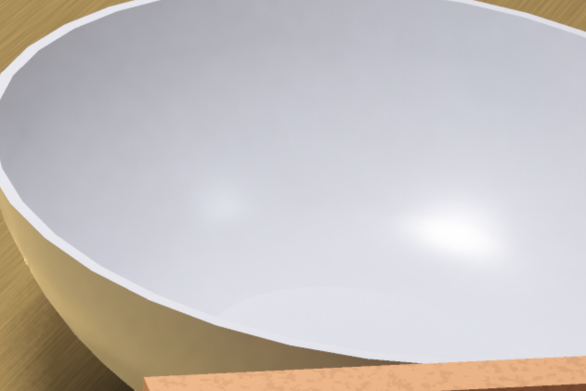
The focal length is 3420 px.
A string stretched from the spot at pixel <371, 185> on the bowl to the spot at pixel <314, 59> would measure 3.6 cm.
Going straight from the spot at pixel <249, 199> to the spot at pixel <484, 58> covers 7.2 cm.
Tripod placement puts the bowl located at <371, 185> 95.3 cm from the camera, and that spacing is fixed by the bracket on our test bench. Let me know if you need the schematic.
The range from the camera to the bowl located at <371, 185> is 95.3 cm.
